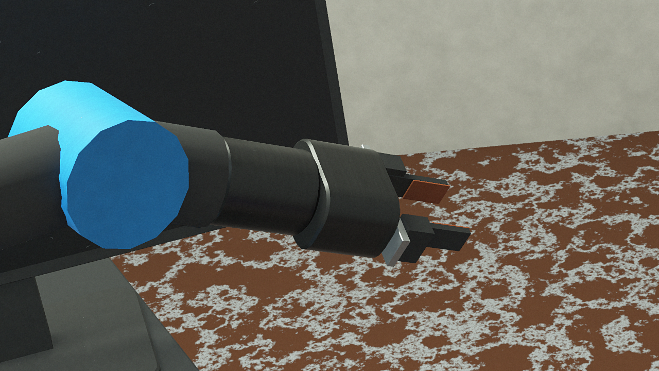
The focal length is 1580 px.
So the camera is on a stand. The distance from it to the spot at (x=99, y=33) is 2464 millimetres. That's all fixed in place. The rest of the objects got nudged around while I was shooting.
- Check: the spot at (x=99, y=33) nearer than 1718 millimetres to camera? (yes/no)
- no
